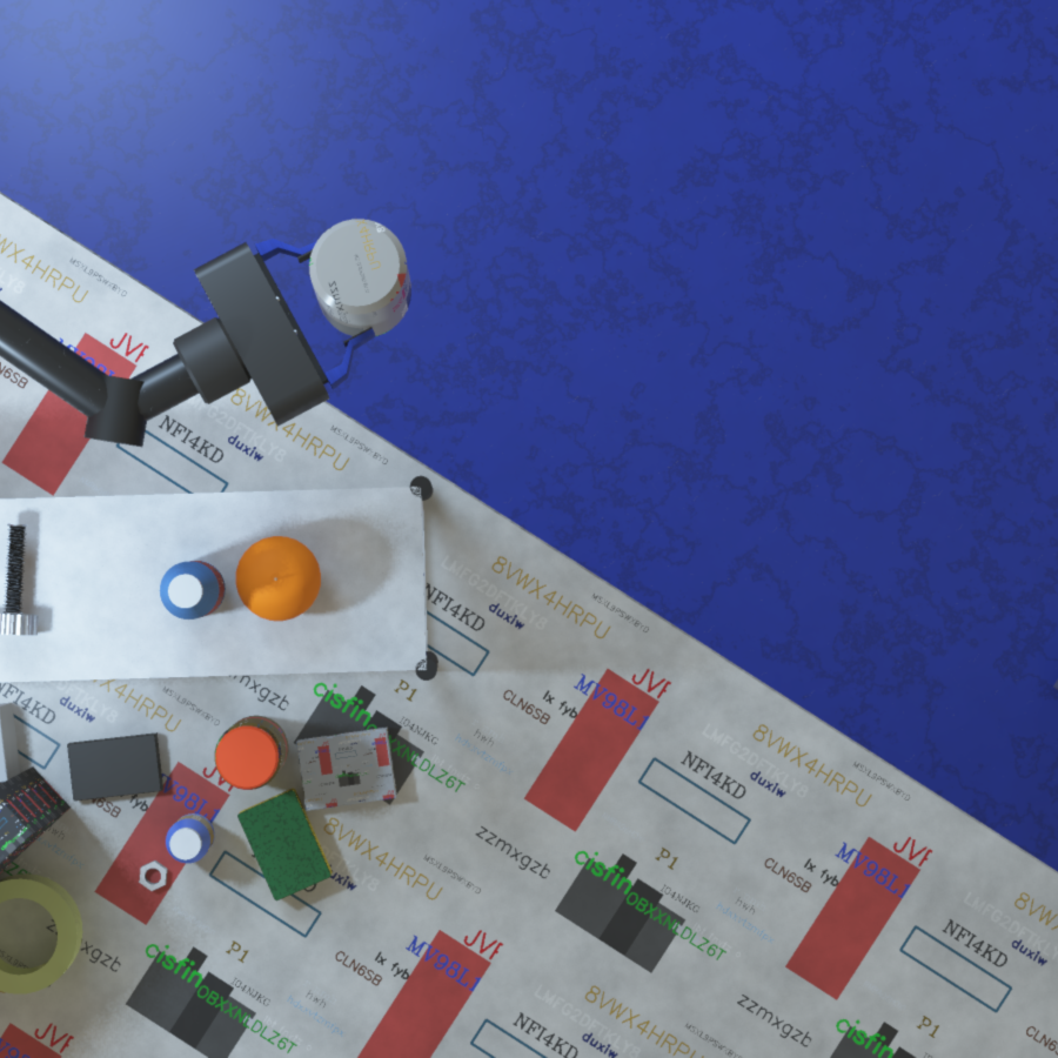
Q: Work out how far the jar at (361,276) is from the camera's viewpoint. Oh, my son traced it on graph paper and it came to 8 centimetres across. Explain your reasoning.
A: Actual size = 8.0 cm (from the question)
Opposite edges: (314, 287), (407, 269)
Apparent size = √((407 − 314)² + (287 − 269)²) = 95 px
Focal length ≈ 3100 px
Depth = focal length × actual size / apparent size = 3100 × 8.0 / 95 = 261.1 cm
